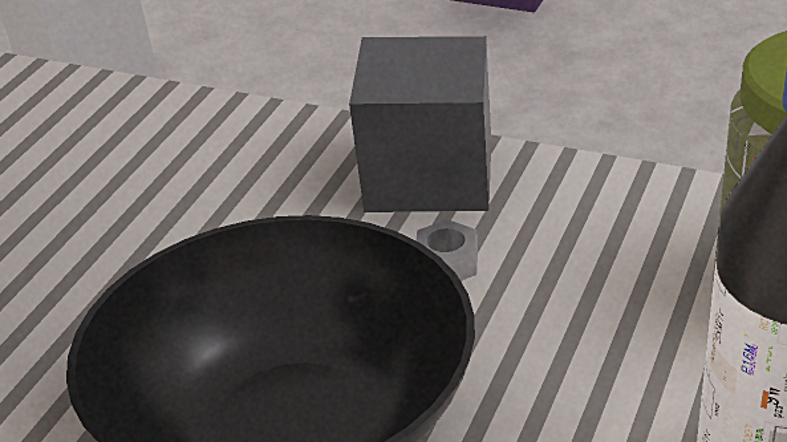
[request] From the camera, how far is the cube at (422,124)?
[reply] 54.3cm
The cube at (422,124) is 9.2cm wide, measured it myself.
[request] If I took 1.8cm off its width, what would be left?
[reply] 7.4cm
